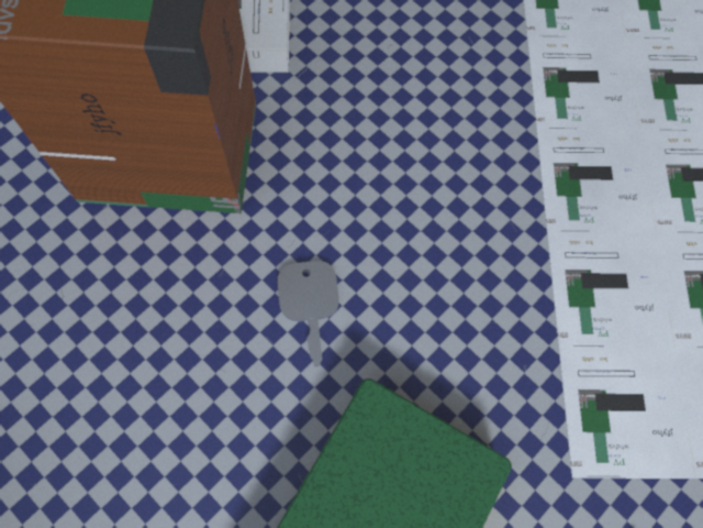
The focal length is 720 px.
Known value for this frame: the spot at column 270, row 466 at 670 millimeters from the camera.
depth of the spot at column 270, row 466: 670 millimeters.
